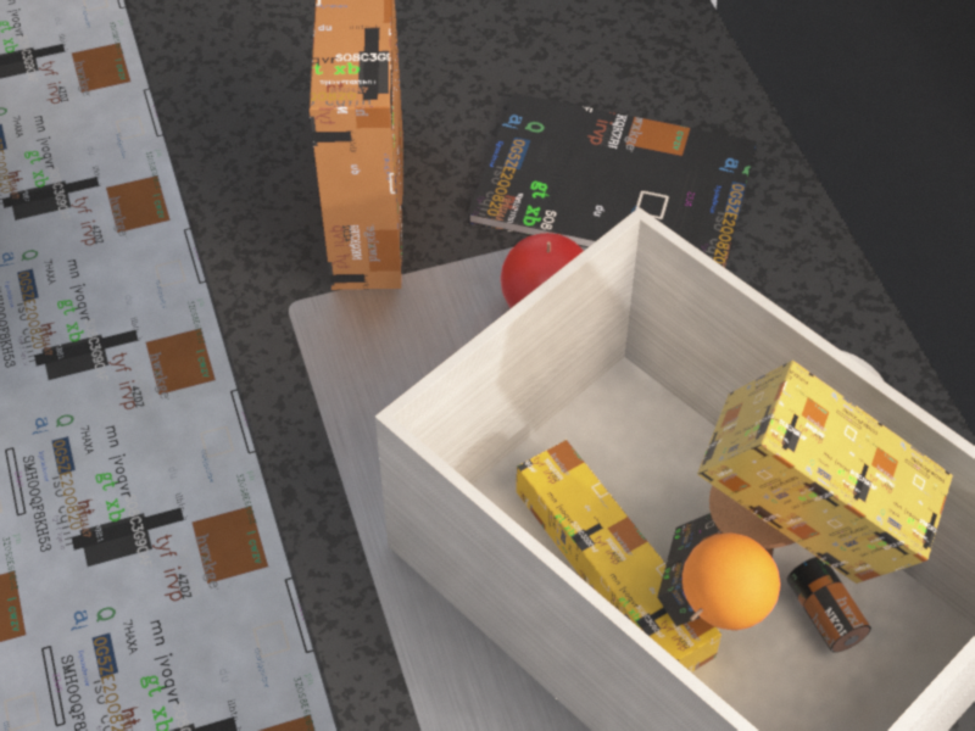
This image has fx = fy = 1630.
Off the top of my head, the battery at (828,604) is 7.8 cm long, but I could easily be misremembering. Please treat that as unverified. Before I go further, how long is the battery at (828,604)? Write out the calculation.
Distance ~ 115.2 cm
Edges: (802, 563), (854, 645)
Size in pixels = sqrt((854 - 802)**2 + (645 - 563)**2) = 97 px
Real size = distance * size in pixels / focal length = 115.2 * 97 / 1630 = 6.9 cm
